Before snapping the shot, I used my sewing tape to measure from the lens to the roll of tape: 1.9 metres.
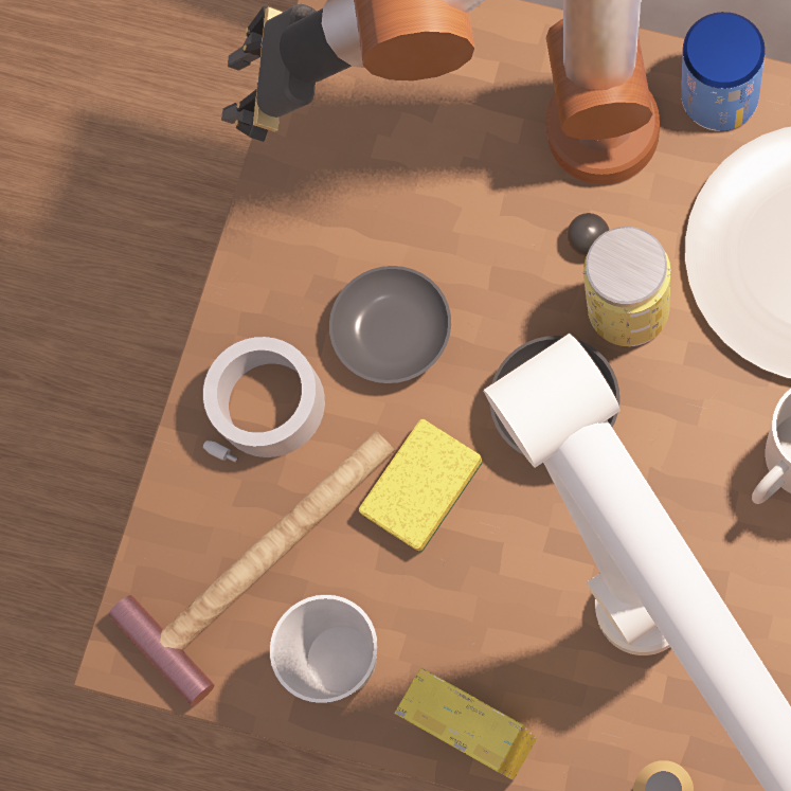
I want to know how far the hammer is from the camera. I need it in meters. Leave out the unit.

1.85

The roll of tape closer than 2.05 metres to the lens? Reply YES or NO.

YES

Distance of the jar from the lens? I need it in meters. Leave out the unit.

1.79

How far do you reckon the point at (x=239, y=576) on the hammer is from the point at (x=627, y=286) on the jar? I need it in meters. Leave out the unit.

0.48

